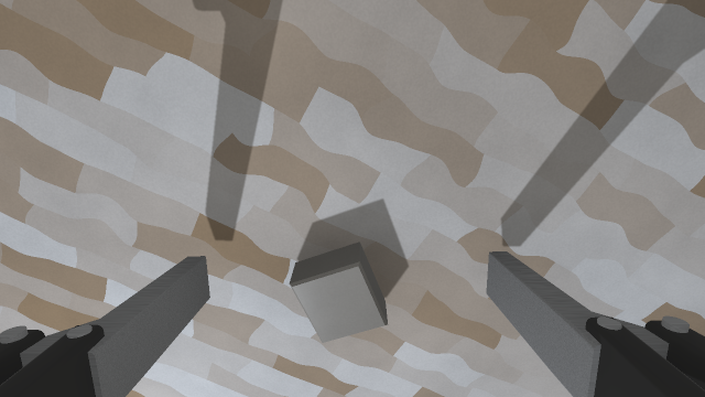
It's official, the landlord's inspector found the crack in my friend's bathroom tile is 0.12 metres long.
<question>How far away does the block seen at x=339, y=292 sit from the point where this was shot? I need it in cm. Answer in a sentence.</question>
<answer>Its depth is about 13.1cm.</answer>
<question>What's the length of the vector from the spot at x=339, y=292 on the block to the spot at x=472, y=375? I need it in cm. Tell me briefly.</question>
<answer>About 9.2cm apart.</answer>
